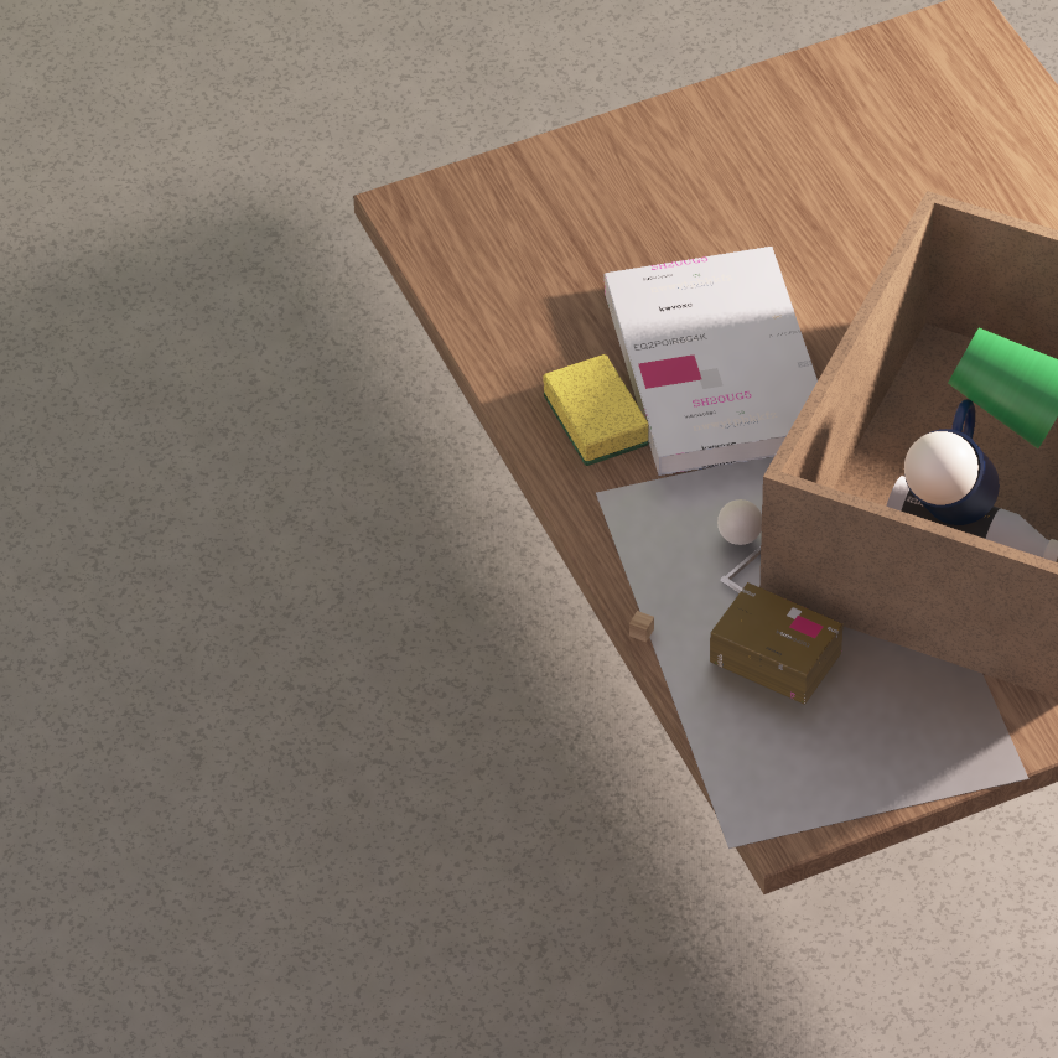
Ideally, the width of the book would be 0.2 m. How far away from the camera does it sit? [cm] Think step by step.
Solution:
Real size ≈ 17.6 cm
Edge pixels: (631, 382), (799, 332)
Size in pixels = √((799 − 631)² + (382 − 332)²) = 175 px
Focal length ≈ 4070 px
Distance from the camera = focal length × real size / size in pixels = 4070 × 17.6 / 175 = 409.3 cm
